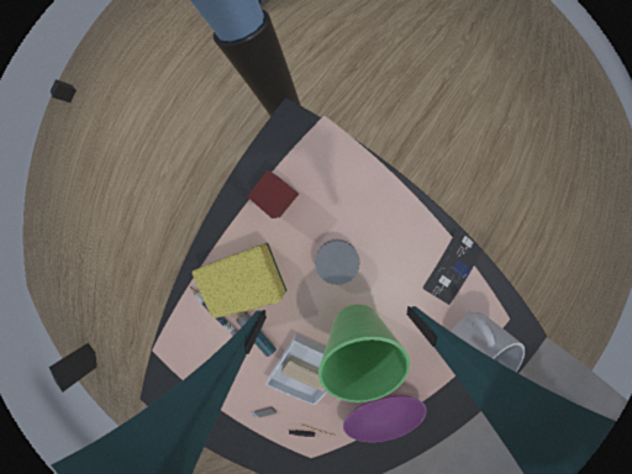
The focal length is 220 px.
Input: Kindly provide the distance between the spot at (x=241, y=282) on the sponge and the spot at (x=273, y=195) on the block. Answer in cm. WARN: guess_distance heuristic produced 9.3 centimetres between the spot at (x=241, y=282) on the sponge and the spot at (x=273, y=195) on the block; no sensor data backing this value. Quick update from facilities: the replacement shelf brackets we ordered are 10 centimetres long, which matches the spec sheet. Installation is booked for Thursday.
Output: 10 centimetres
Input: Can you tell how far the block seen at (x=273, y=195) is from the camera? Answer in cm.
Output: 21 centimetres
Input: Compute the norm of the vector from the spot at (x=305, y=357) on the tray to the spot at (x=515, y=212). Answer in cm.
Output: 118.7 centimetres
